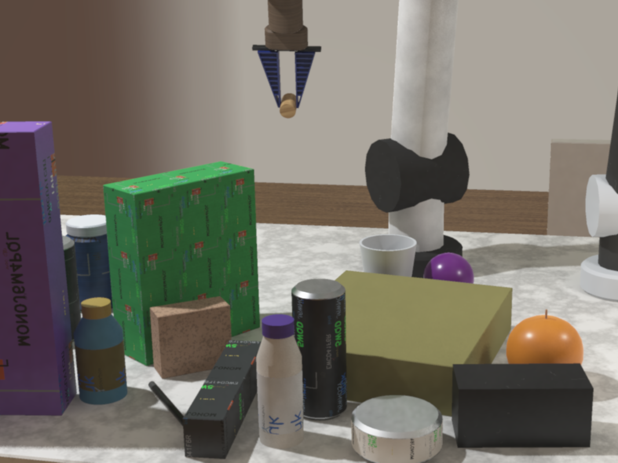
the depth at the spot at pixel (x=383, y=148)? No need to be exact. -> 141cm
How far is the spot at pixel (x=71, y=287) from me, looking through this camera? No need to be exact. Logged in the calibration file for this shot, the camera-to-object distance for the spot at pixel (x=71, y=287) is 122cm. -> 122cm
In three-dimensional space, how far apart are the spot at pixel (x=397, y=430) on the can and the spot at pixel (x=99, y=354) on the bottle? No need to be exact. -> 32cm
